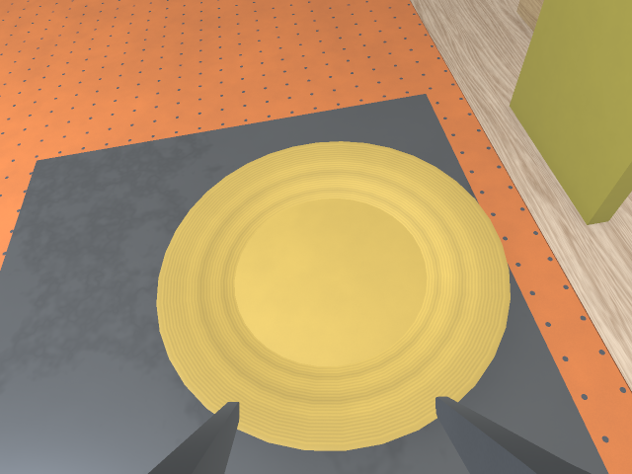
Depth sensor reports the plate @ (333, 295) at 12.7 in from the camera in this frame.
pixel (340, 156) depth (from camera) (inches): 15.3
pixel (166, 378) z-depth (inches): 11.9
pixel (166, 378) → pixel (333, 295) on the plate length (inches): 5.2
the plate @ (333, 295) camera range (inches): 12.7
